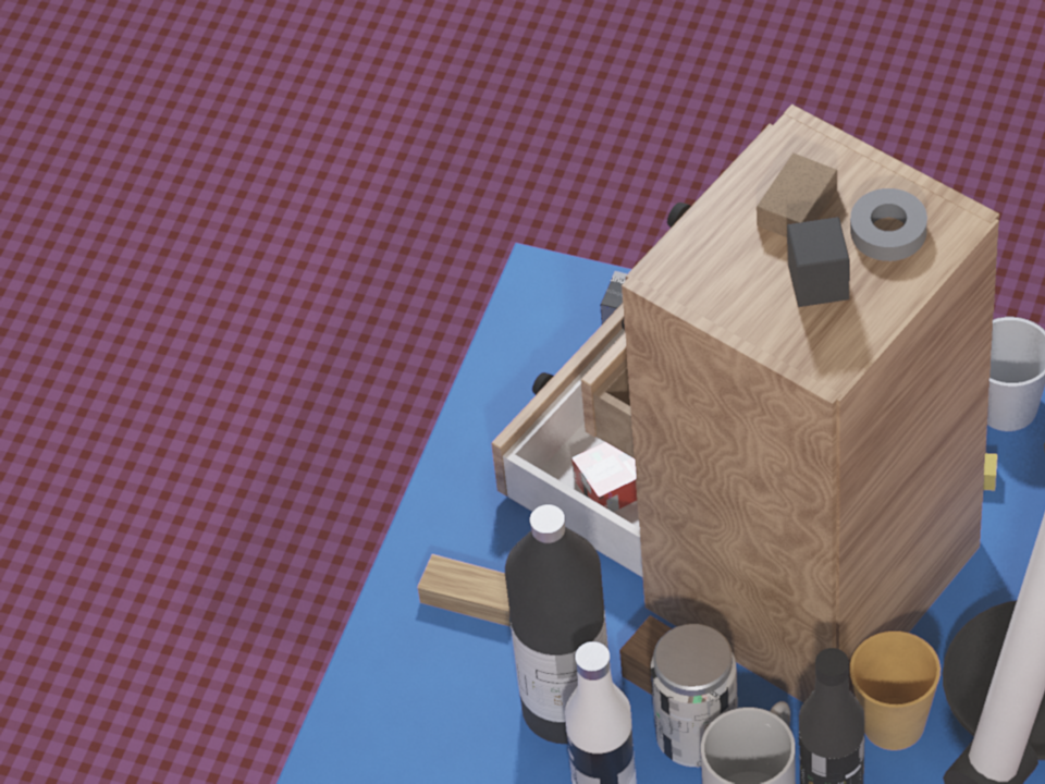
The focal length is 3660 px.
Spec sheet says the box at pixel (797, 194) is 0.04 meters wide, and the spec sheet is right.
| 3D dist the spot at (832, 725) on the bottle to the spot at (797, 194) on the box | 0.38 meters |
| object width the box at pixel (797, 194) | 0.04 meters |
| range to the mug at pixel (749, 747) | 2.68 meters |
